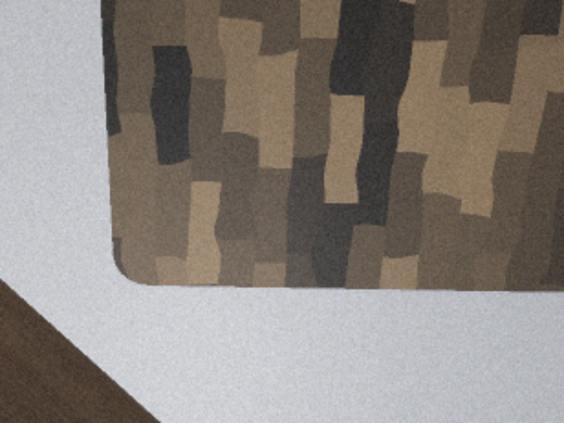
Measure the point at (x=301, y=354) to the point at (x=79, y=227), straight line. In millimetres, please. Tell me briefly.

Somewhere around 91 mm.

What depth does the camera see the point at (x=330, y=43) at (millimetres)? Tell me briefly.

I'd say 243 mm.

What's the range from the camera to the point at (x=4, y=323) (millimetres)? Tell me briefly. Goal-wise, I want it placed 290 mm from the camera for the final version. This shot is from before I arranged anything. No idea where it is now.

It's 1187 mm away.

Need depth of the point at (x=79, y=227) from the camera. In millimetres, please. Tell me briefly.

Estimated at 266 mm.

